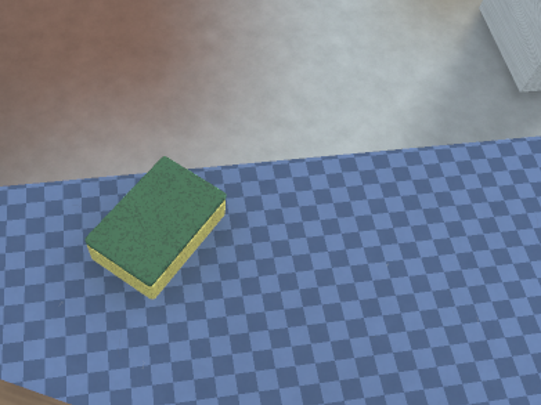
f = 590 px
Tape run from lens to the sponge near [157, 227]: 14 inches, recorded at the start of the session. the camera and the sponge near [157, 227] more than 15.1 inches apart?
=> no
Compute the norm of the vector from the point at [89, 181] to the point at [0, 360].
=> 5.2 inches
